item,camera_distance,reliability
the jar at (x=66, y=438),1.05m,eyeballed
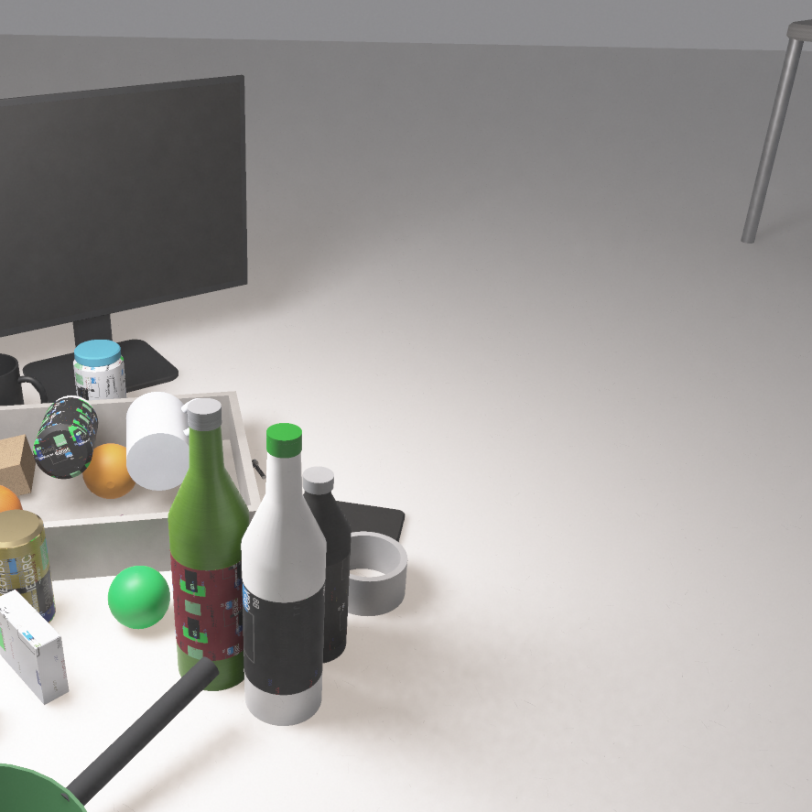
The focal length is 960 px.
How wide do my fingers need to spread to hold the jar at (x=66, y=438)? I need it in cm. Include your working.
Depth ≈ 115.5 cm
Edges: (39, 430), (93, 443)
Apparent size = √((93 − 39)² + (443 − 430)²) = 56 px
True size = depth × apparent size ÷ focal length = 115.5 × 56 ÷ 960 = 6.7 cm
